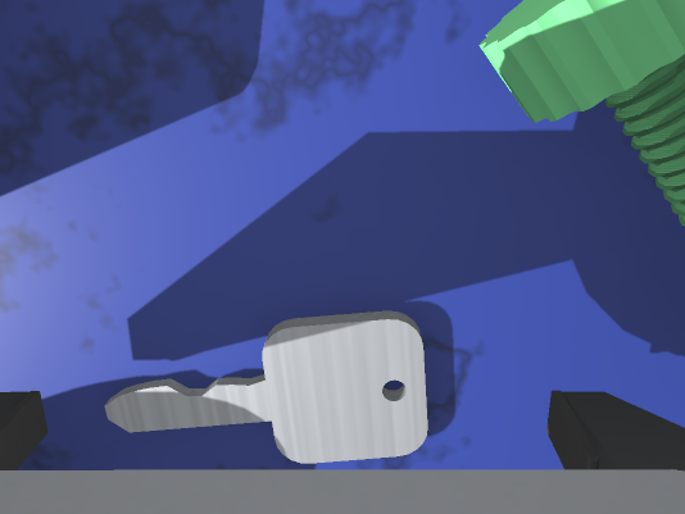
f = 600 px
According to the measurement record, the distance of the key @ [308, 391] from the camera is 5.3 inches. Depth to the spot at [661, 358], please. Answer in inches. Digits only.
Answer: 5.3
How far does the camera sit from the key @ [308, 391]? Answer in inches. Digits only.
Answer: 5.3
